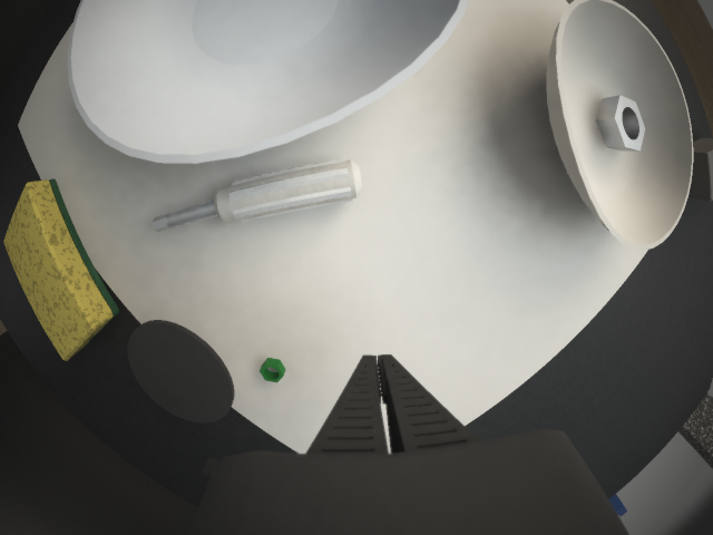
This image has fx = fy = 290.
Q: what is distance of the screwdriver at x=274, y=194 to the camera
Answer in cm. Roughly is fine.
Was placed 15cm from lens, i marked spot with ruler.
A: 15cm.
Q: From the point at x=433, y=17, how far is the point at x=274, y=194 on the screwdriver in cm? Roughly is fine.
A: 13cm.
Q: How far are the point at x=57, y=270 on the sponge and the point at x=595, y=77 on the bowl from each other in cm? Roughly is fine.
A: 46cm.
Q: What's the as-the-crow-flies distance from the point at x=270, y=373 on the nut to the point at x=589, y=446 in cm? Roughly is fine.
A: 49cm.
